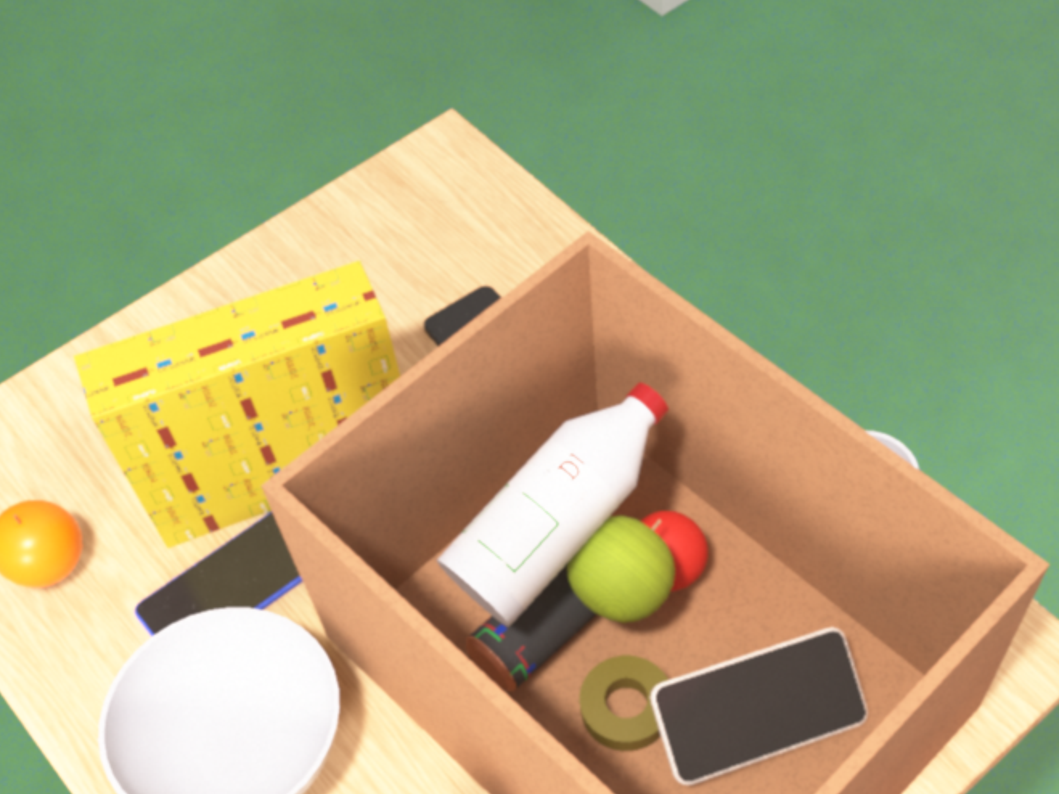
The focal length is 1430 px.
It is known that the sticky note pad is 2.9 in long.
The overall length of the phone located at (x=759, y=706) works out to 6 in.
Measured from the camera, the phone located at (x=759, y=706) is 40.7 in away.
